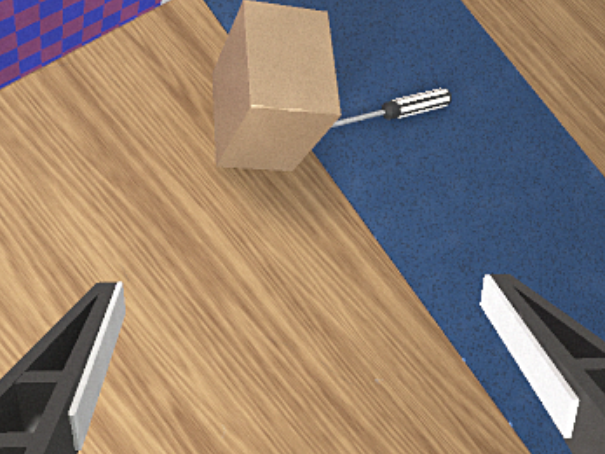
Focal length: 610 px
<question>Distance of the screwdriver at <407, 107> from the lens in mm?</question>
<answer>419 mm</answer>
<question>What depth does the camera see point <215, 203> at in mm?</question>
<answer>361 mm</answer>
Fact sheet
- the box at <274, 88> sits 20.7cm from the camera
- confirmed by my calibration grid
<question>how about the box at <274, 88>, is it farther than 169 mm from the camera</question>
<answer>yes</answer>
